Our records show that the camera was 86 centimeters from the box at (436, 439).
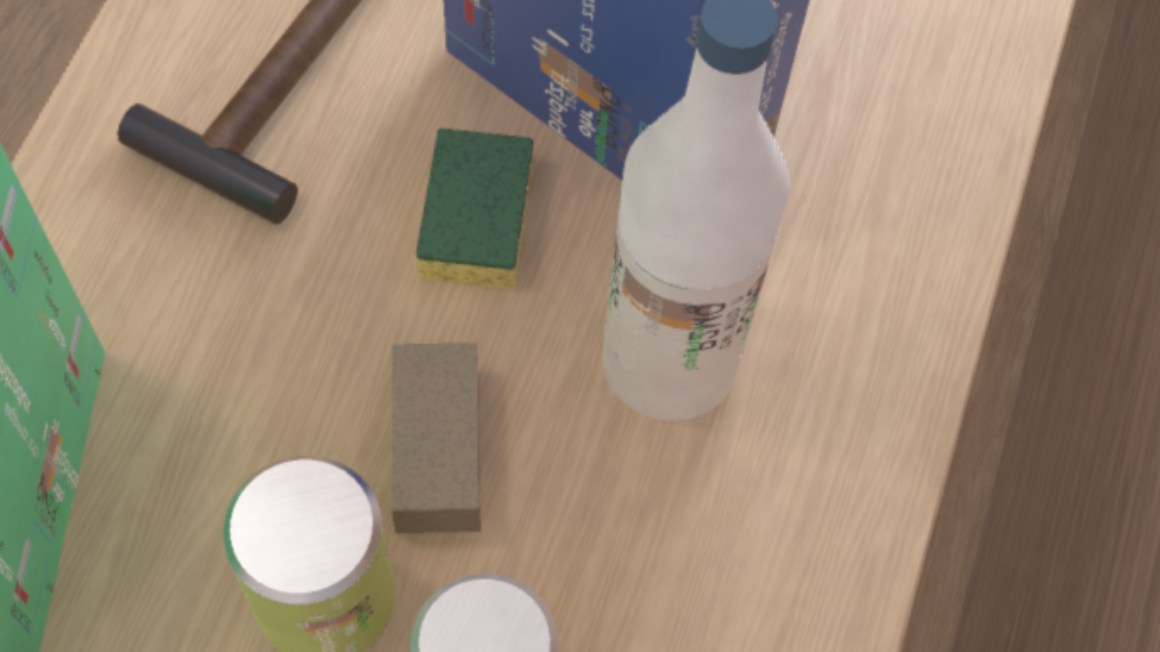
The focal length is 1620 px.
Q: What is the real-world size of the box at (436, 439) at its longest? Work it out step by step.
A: Distance = 86.0 cm (given)
Endpoints: (436, 344), (436, 532)
Size in pixels = 532 - 344 = 188 px
Real size = distance * size in pixels / focal length = 86.0 * 188 / 1620 = 10.0 cm
